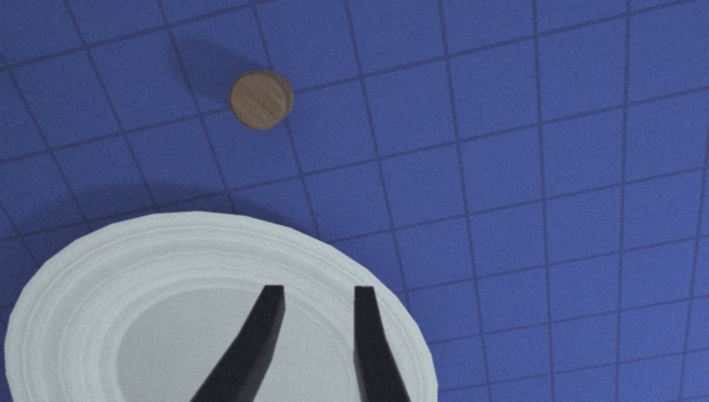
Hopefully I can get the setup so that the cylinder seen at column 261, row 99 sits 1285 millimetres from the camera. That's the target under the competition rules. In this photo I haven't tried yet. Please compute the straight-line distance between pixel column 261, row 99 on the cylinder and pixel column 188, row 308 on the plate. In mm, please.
Roughly 142 millimetres in a straight line.
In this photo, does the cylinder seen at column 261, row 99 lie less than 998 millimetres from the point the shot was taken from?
Yep
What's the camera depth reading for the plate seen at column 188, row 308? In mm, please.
It's about 228 millimetres away.
